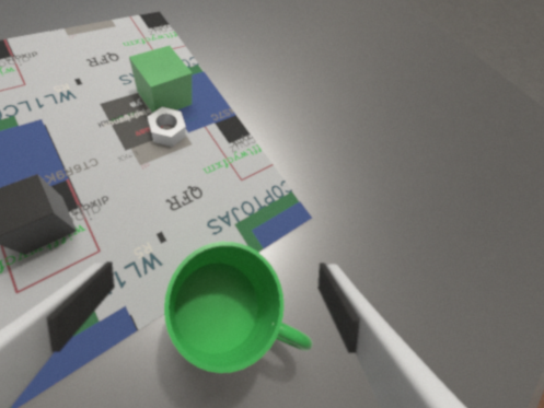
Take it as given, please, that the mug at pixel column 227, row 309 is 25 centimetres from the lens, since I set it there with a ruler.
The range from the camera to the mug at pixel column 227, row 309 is 25 centimetres.
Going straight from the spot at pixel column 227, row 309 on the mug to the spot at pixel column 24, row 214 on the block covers 18 centimetres.
